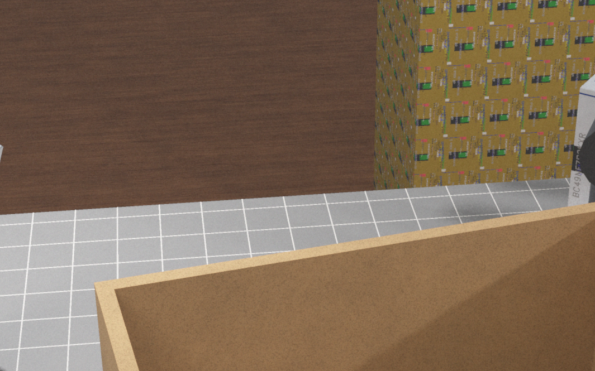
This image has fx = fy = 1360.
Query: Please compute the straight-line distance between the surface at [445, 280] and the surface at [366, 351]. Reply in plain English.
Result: Roughly 8 centimetres.
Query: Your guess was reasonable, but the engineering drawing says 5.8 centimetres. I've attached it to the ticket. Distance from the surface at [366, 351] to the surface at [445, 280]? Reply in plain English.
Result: 5.8 centimetres
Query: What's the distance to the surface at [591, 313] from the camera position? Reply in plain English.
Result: 77.3 centimetres from the camera.
